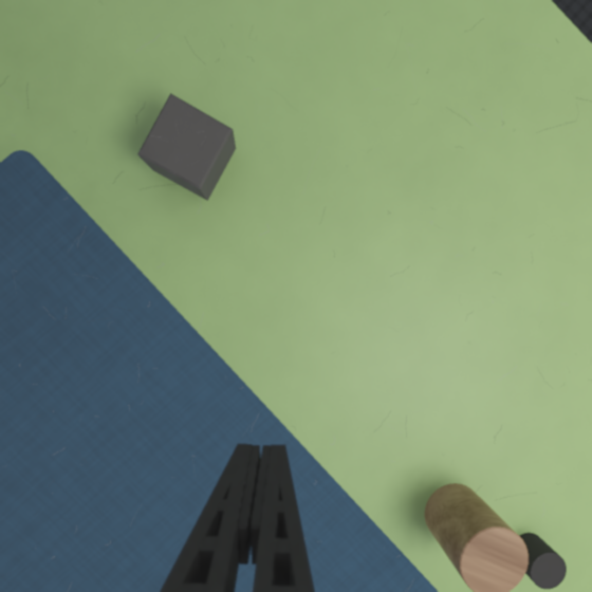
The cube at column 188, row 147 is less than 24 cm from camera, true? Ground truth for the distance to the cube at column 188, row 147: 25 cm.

No

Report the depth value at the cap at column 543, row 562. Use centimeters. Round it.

30 cm

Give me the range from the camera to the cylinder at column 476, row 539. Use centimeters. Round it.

26 cm

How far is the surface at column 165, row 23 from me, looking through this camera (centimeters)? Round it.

28 cm

